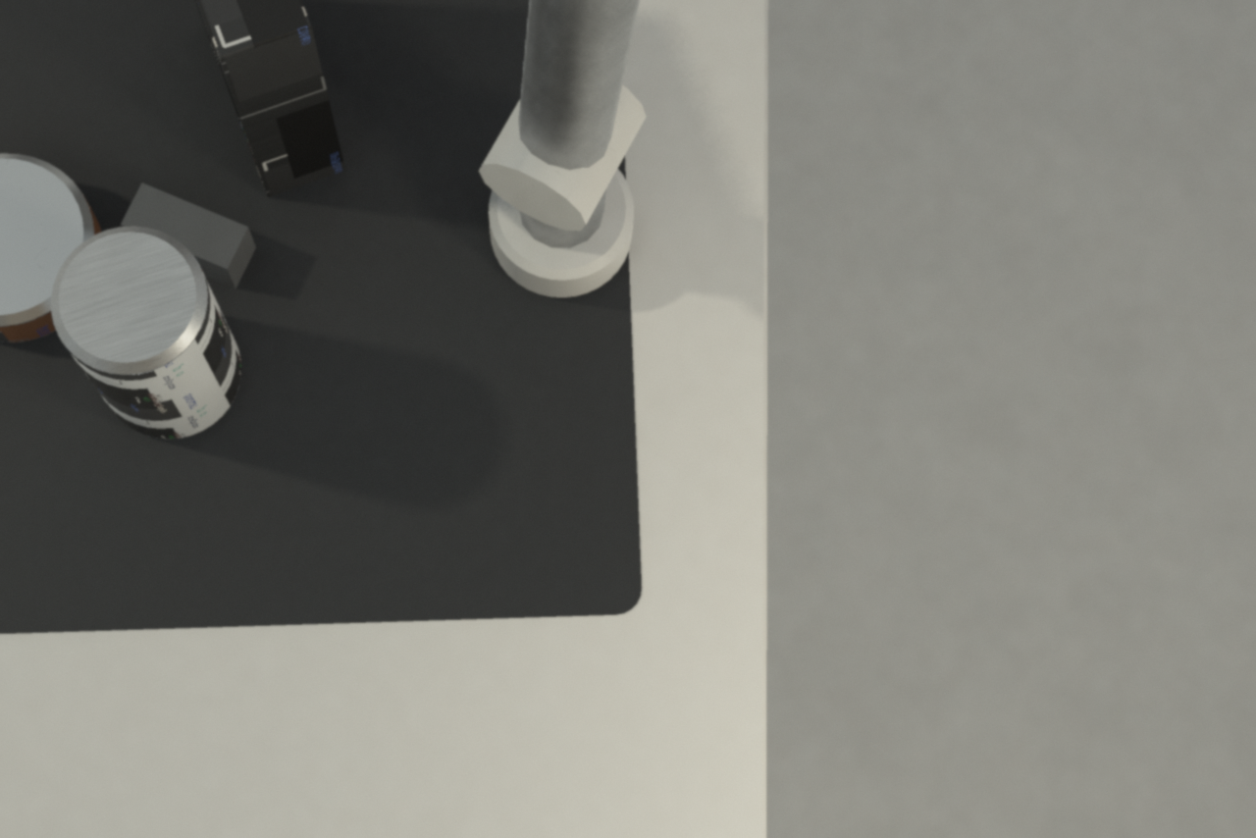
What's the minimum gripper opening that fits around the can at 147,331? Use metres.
approx. 0.063 m
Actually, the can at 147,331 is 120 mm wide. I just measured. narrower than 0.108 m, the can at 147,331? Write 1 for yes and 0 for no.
0
